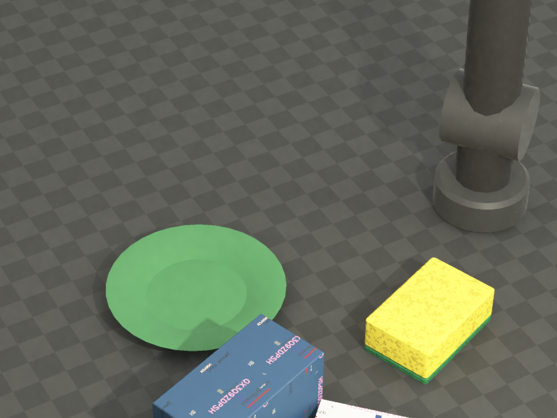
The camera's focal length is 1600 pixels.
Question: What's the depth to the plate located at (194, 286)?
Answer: approx. 1.36 m

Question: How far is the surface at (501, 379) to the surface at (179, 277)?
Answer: approx. 0.29 m

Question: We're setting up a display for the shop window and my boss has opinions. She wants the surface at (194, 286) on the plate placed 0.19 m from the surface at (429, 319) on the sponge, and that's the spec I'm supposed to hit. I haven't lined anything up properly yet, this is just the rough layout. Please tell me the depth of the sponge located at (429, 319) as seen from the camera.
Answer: approx. 1.29 m

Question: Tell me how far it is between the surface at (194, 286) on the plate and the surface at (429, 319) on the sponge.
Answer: approx. 0.21 m

